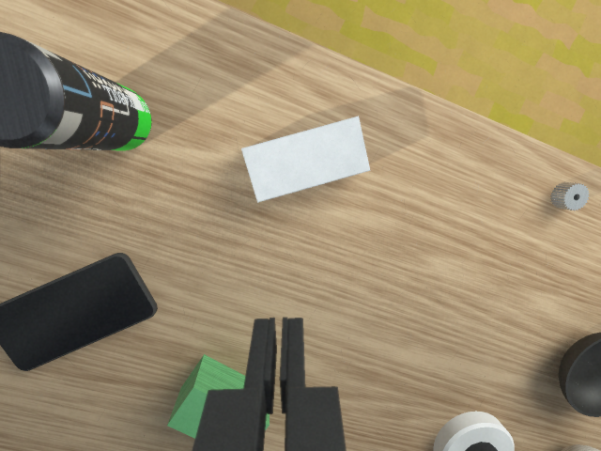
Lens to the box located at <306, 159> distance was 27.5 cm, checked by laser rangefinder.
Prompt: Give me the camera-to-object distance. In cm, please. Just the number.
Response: 27.5

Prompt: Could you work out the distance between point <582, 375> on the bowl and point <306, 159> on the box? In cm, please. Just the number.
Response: 41.8

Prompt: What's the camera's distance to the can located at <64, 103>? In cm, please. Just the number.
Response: 16.3

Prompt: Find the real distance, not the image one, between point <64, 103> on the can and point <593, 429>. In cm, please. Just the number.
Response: 63.2

